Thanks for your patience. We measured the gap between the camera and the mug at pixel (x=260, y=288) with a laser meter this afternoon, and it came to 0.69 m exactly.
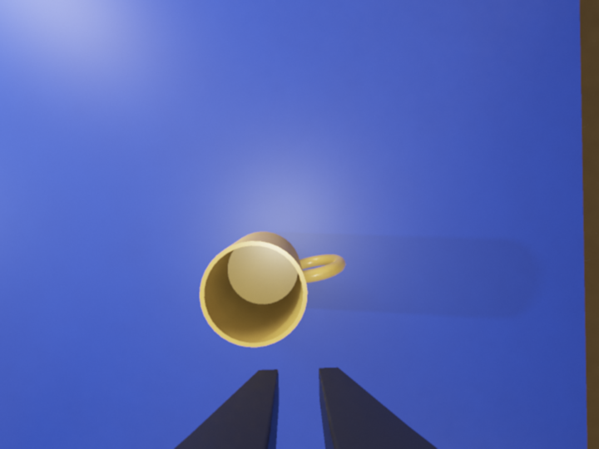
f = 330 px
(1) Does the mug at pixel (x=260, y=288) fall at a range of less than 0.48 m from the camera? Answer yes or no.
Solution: No
